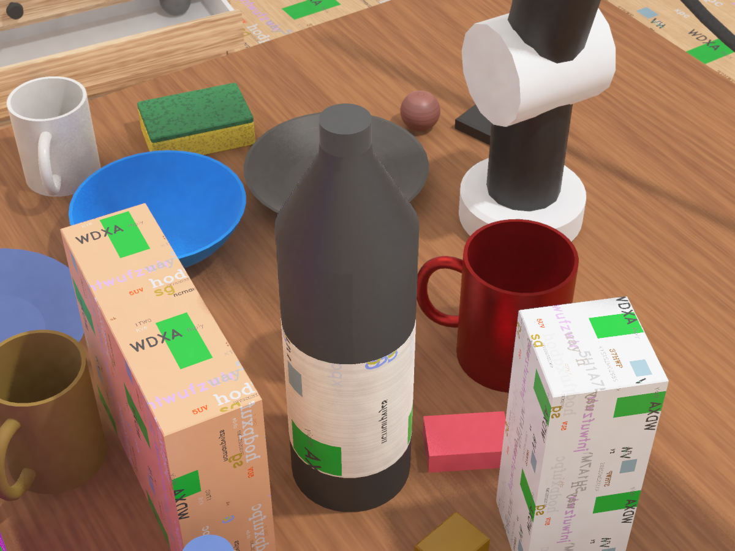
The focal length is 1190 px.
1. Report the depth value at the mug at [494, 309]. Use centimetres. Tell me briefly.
88.1 cm.
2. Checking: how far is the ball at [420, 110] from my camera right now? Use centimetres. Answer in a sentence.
I'd estimate 116.1 cm.
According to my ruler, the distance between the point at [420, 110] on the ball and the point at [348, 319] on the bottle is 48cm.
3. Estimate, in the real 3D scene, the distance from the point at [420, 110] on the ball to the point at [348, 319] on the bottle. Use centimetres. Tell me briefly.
Straight line: 48 cm.
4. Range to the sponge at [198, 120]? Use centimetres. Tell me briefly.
Depth: 114 cm.
